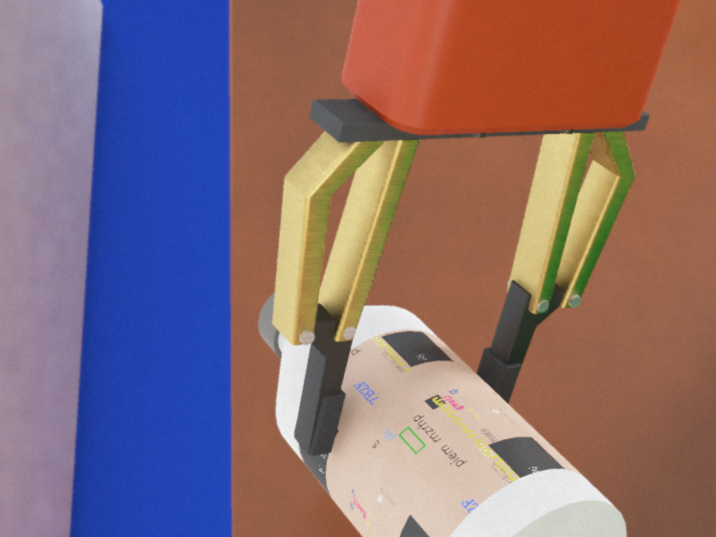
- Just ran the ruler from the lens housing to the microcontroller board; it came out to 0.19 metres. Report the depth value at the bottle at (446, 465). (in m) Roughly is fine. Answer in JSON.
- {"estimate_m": 0.38}
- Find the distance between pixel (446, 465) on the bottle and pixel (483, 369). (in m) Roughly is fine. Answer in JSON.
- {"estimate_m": 0.07}
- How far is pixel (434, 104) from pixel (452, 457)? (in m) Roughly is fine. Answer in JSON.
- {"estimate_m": 0.11}
